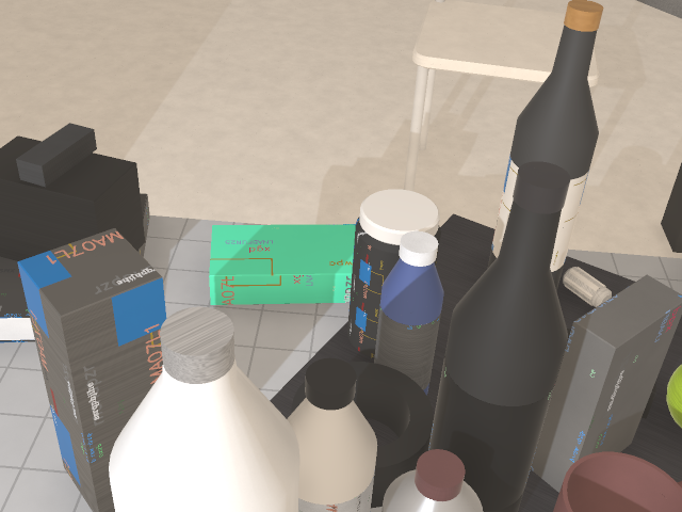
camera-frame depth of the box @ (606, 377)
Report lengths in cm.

58.2 centimeters

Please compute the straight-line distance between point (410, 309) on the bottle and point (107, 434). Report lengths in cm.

25 centimeters

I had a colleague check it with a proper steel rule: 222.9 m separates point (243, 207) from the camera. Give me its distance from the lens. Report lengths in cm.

I think there's been a mix-up: it looks like 222.9 centimeters, not 222.9 m.

